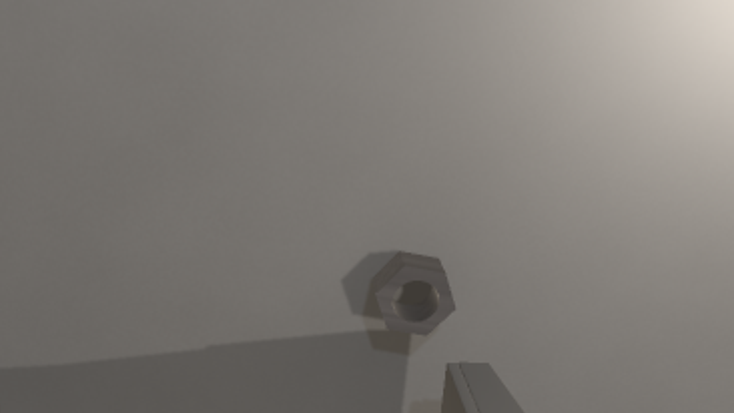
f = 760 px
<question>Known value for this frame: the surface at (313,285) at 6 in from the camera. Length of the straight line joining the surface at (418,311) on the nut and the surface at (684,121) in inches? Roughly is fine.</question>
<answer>2</answer>
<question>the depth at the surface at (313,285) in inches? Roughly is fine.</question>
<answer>6</answer>
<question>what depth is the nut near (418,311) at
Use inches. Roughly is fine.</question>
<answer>6</answer>
